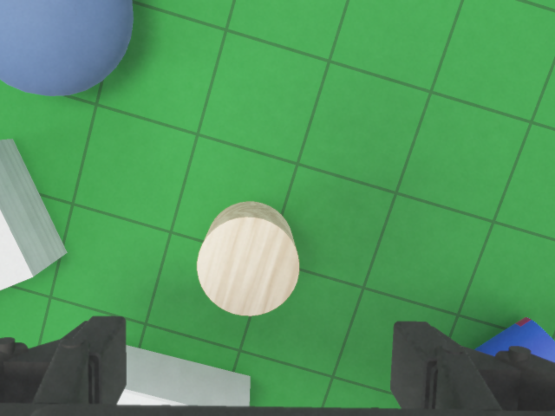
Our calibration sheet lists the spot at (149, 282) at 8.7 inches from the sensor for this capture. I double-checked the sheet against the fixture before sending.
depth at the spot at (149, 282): 8.7 inches
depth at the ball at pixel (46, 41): 6.1 inches
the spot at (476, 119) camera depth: 8.4 inches
